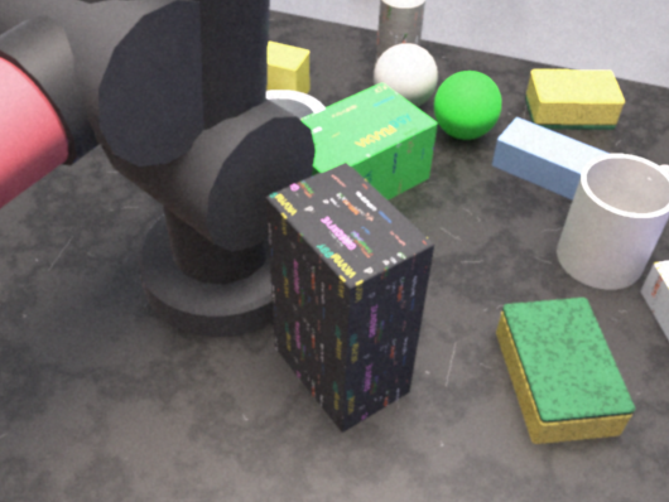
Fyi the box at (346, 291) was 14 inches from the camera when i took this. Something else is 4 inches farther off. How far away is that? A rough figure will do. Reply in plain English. It works out to 18 inches.
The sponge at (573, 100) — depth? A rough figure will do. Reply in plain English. The depth is 24 inches.
